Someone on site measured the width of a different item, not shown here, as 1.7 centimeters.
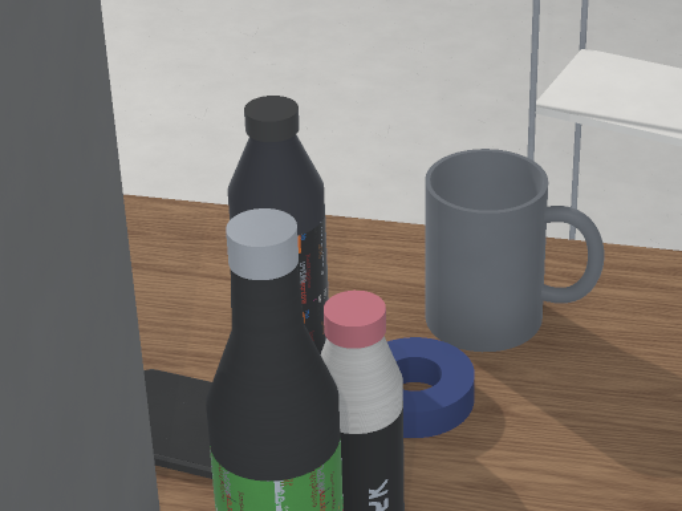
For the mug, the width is 10.7 centimeters.
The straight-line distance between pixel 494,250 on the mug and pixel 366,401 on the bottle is 19.3 centimeters.
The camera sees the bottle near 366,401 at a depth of 79.6 centimeters.
